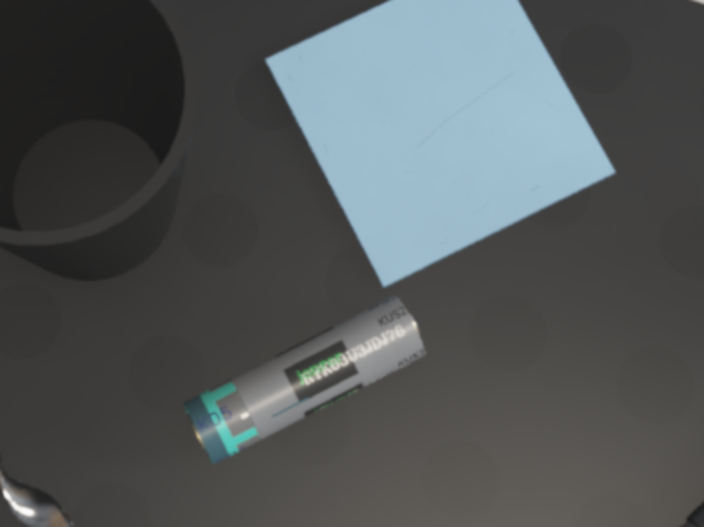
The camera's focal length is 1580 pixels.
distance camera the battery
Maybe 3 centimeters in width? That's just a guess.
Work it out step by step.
True size ≈ 1.7 cm
Edge pixels: (291, 349), (321, 408)
Size in pixels = √((321 - 291)² + (408 - 349)²) = 66 px
Distance = focal length × true size / size in pixels = 1580 × 1.7 / 66 = 40.7 cm
